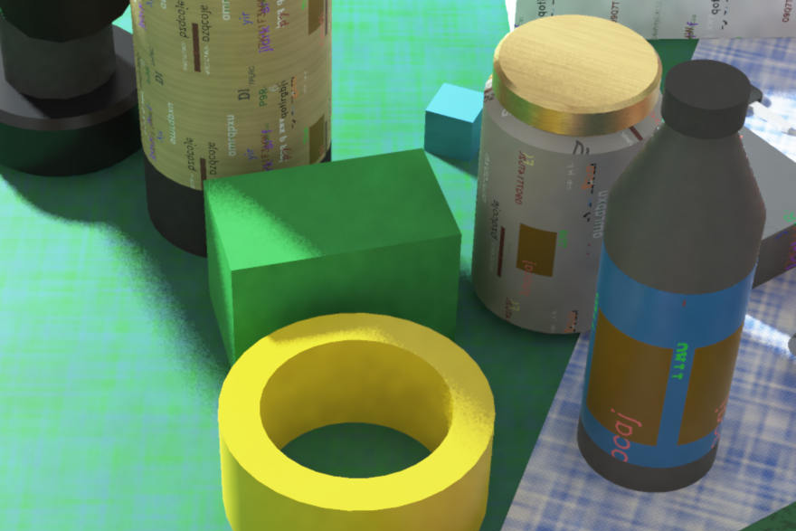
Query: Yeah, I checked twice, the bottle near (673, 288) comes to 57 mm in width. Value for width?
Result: You said it's 57 mm.
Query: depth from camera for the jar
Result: Depth: 762 mm.
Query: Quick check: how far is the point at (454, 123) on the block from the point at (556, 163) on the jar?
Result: Straight line: 158 mm.
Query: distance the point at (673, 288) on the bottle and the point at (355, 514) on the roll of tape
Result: It comes to 144 mm.
